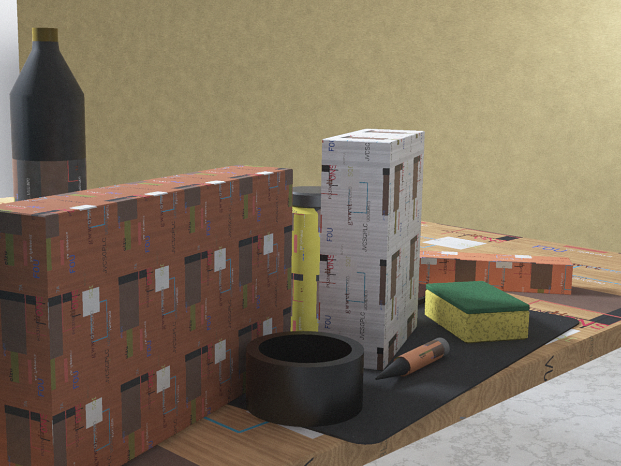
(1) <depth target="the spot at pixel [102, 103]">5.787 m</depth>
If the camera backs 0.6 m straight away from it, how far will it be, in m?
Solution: 6.387 m.
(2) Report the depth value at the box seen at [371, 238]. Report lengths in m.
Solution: 0.814 m.
